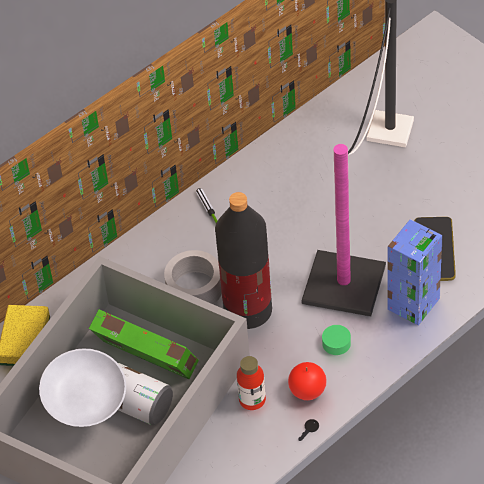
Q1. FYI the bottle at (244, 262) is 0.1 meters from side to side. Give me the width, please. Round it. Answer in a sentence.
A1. That's given as 0.1 meters.

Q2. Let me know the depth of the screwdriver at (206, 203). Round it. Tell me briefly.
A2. 4.1 meters from the camera.

